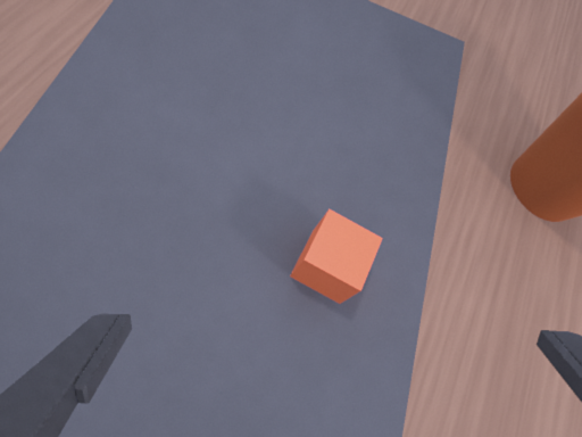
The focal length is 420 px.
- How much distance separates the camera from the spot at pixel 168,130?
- It's about 26.6 cm away.
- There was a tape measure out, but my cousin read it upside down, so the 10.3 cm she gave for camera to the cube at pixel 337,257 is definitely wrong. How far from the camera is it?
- I'd estimate 22.1 cm.
